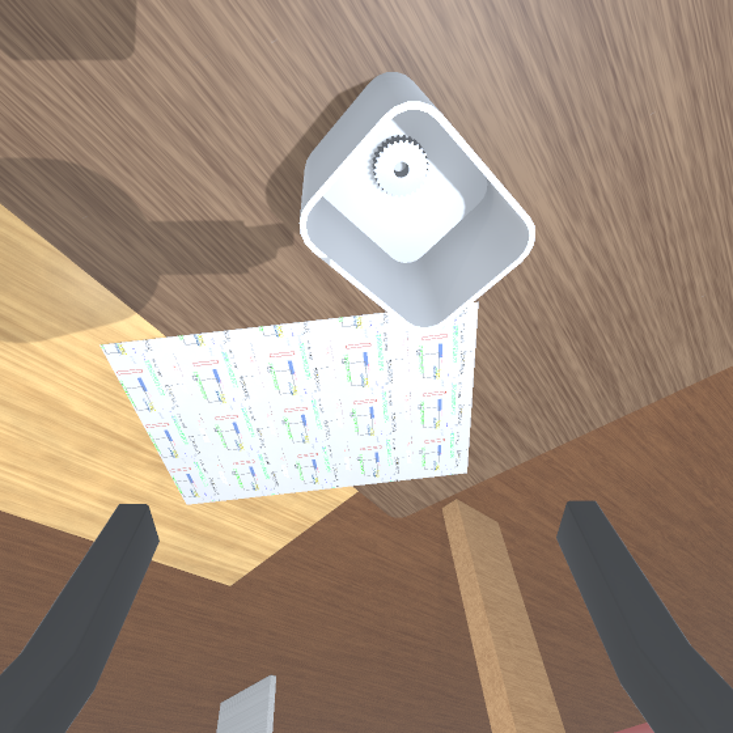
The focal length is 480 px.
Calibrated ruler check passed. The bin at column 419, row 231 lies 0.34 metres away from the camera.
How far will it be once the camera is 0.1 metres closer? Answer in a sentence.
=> It works out to 0.24 metres.
